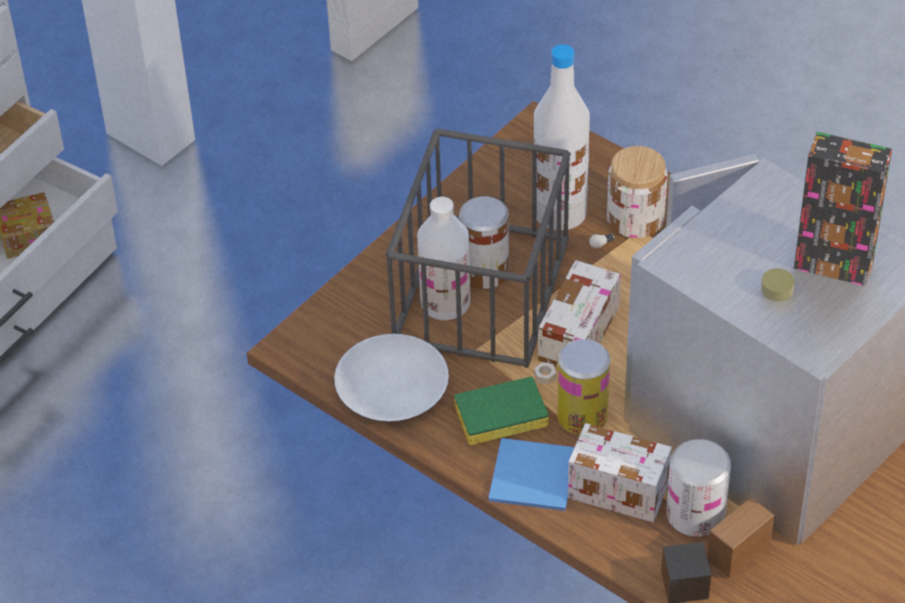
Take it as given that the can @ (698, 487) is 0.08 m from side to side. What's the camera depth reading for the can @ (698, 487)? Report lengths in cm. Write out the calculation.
Real size ≈ 8.0 cm, as given
Endpoints: (668, 485), (727, 490)
Size in the image = √((727 - 668)² + (490 - 485)²) = 59 px
Focal length ≈ 2250 px
Depth = focal length · real size / size in the image = 2250 · 8.0 / 59 = 305.1 cm
